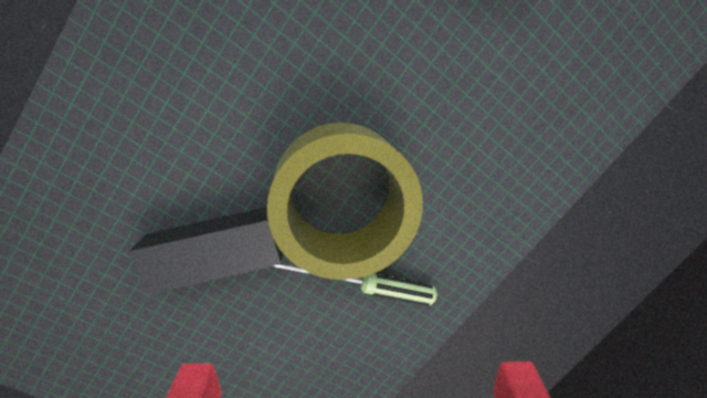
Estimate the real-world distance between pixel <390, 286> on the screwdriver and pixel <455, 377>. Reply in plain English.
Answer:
The distance is about 5.7 in.
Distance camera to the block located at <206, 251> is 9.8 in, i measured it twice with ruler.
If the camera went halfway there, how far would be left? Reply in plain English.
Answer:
That would be 4.9 in.
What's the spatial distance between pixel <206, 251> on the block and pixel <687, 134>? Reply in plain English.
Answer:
It comes to 15.4 in.
